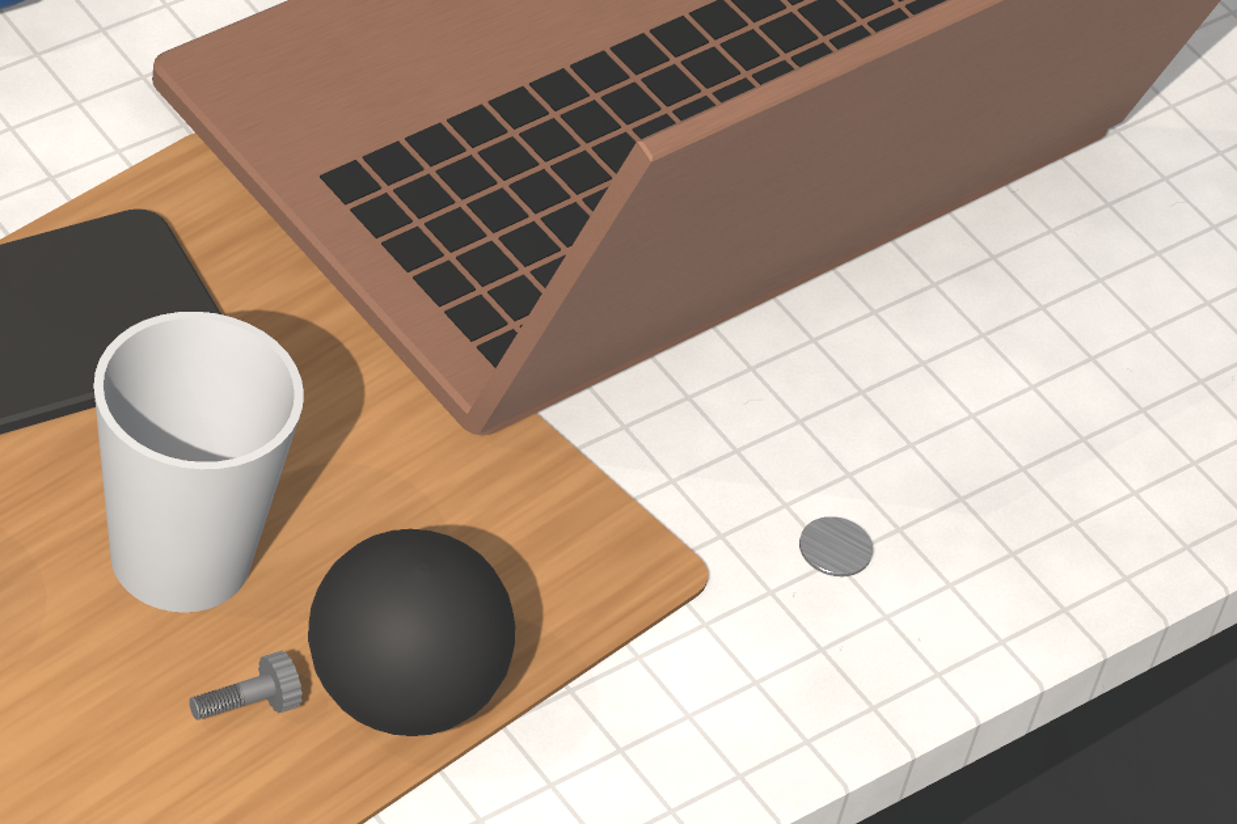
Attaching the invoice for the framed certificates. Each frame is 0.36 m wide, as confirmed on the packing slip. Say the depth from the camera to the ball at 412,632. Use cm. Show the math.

Physical size ≈ 6.5 cm
Edge pixels: (308, 632), (514, 632)
Size in the image = 514 - 308 = 206 px
Focal length ≈ 4230 px
Depth = focal length * physical size / size in the image = 4230 * 6.5 / 206 = 133.5 cm
